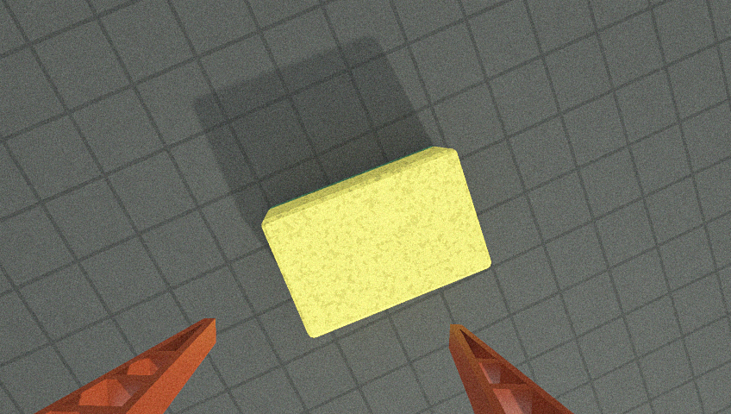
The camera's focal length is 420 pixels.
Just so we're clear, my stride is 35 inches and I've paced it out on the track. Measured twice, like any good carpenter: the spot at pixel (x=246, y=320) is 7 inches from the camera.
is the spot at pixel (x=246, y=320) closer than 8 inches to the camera yes
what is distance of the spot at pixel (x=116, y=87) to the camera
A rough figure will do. 6 inches
